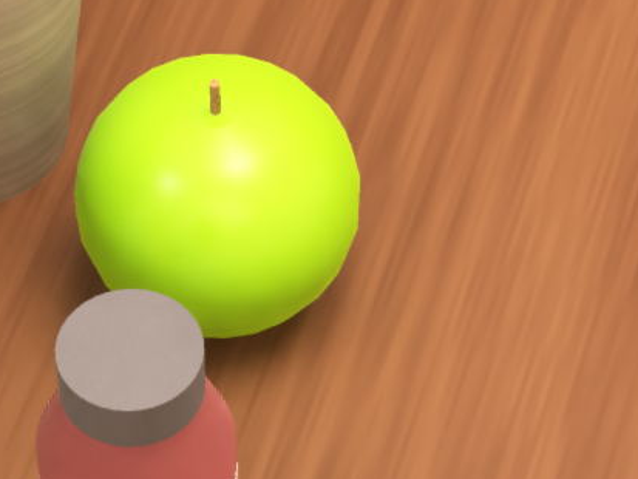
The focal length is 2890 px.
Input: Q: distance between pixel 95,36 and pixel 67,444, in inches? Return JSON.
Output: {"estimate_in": 8.1}
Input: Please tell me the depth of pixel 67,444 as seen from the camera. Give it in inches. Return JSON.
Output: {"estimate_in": 23.3}
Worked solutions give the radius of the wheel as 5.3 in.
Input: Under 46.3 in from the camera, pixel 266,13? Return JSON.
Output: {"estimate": true}
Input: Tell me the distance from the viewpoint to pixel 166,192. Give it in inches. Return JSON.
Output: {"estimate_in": 26.3}
